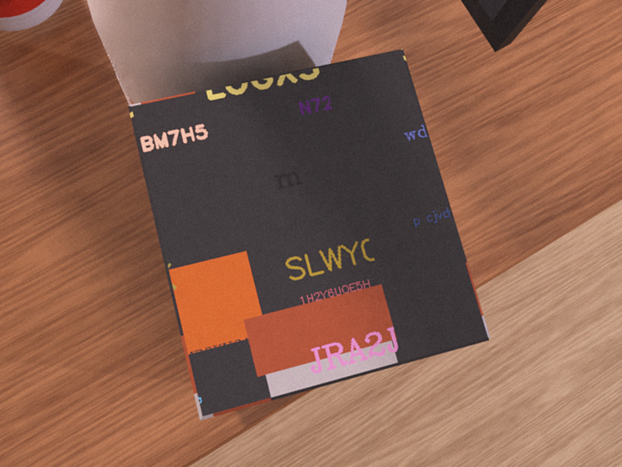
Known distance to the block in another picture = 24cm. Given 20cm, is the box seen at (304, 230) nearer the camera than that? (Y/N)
Y
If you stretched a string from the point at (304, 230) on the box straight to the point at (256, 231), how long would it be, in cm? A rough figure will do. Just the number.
1
